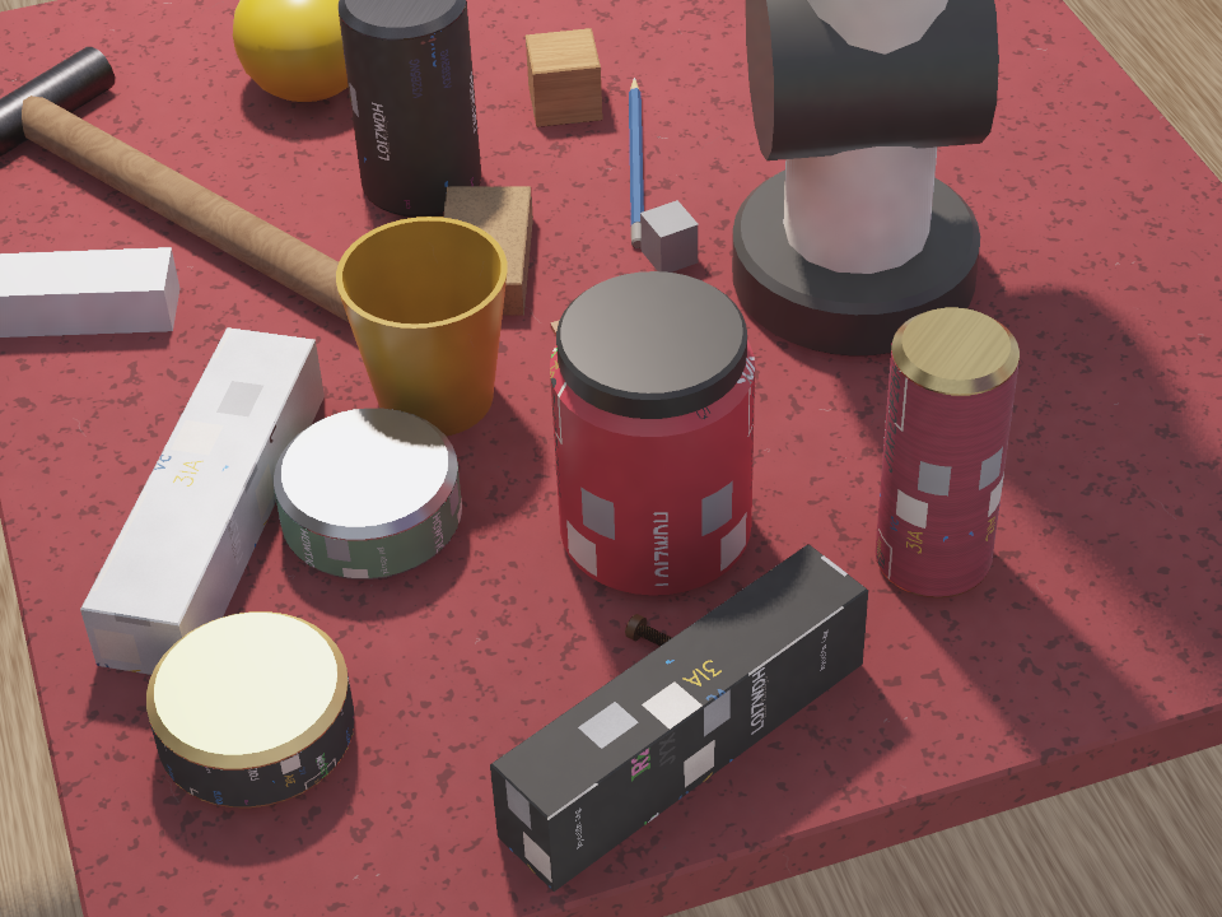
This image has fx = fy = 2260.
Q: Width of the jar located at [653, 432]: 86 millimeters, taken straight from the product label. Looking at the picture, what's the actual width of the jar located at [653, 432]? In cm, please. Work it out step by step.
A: Real size = 8.6 cm (from the question)
There's nothing to calculate: the width is 8.6 cm.
